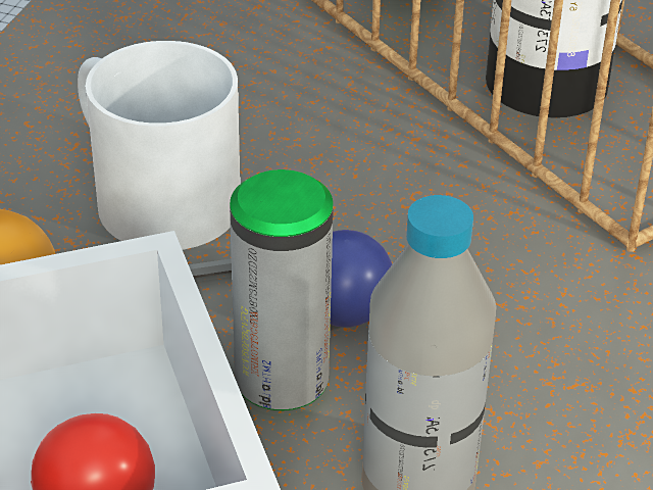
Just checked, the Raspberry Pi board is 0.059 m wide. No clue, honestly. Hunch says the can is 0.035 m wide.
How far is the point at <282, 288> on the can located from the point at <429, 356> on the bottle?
roughly 0.106 m
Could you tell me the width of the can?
roughly 0.051 m
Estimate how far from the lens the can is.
roughly 0.789 m
